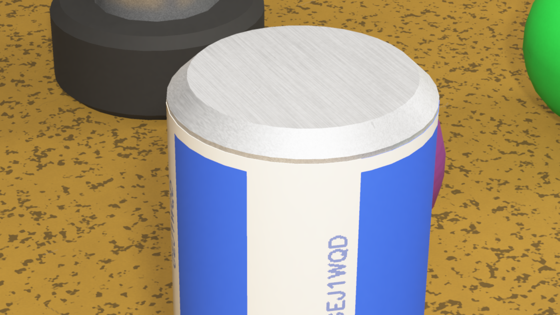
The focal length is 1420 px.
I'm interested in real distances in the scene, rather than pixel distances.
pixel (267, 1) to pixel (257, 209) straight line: 38.9 centimetres
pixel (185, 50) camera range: 52.5 centimetres
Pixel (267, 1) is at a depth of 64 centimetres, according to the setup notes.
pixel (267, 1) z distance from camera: 64 centimetres
